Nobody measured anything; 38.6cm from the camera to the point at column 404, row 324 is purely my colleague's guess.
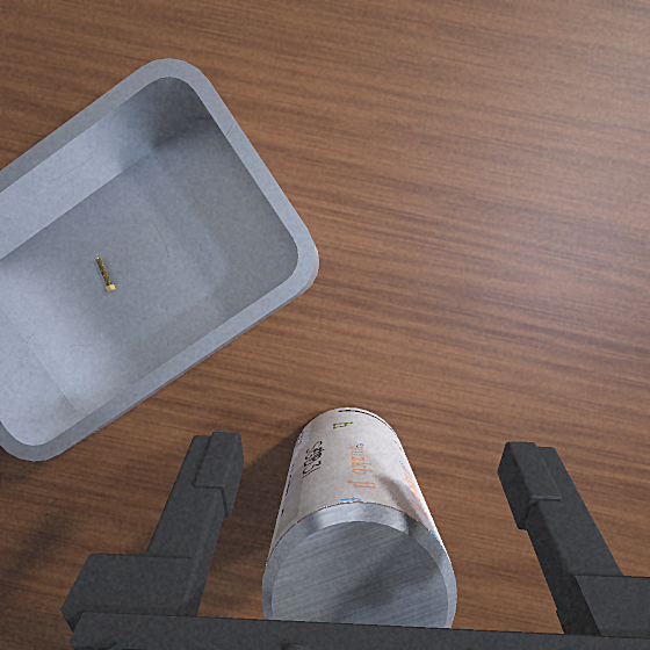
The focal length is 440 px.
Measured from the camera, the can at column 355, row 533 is 14.1cm away.
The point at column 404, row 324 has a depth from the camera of 25.7cm.
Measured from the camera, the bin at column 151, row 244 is 25.2cm away.
